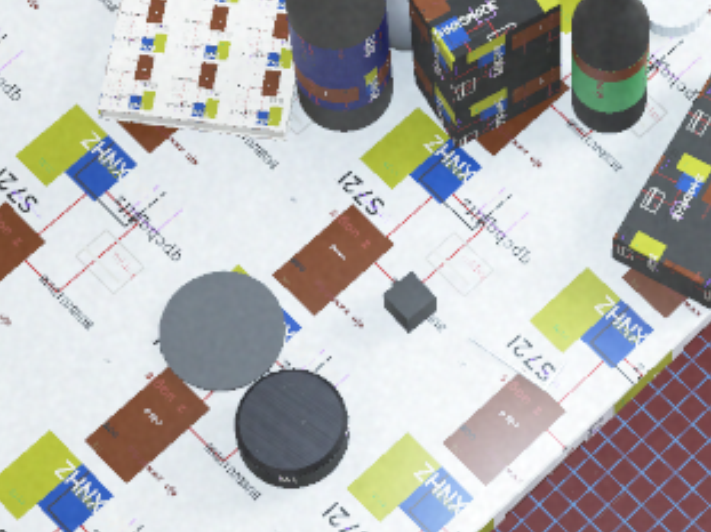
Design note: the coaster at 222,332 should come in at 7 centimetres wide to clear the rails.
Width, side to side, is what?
10 centimetres

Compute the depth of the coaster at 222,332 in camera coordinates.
300 centimetres

